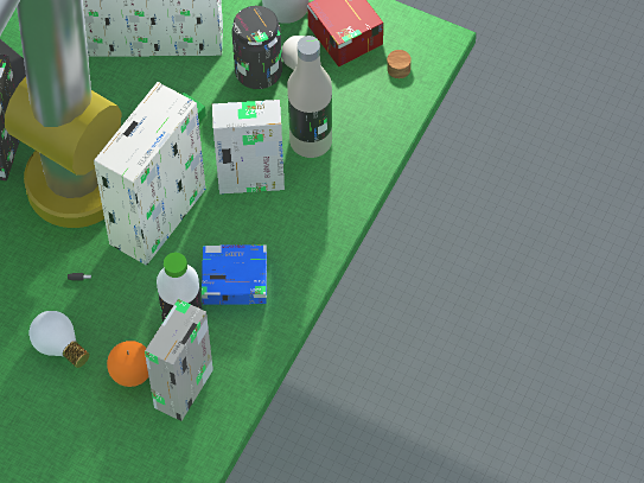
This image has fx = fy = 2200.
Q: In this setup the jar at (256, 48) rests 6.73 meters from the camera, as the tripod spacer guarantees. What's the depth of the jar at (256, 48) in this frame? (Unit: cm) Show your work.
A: Distance ~ 673.0 cm (given)
There's nothing to calculate: the depth is 673.0 cm.
